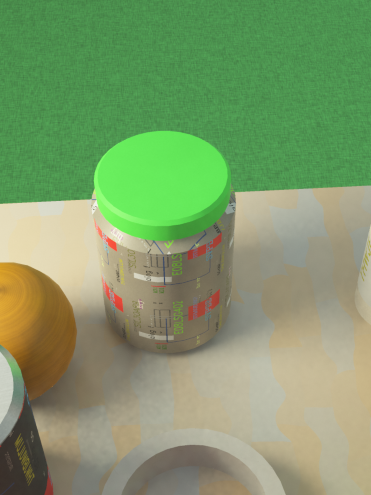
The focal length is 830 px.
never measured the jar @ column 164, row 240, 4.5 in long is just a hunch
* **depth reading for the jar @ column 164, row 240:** 16.9 in
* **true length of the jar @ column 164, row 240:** 5.2 in
